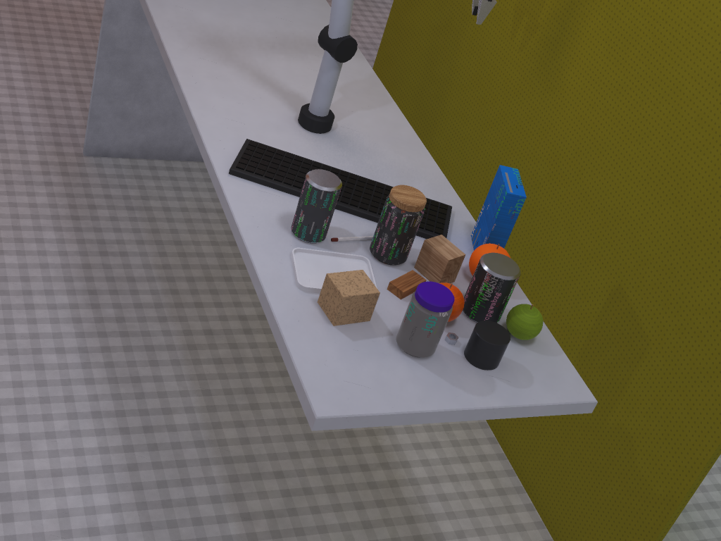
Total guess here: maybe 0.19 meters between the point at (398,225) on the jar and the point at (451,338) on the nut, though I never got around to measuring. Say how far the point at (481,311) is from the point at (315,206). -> Roughly 0.34 meters.
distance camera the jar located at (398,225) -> Depth: 1.88 meters.
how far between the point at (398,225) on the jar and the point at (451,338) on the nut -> About 0.23 meters apart.
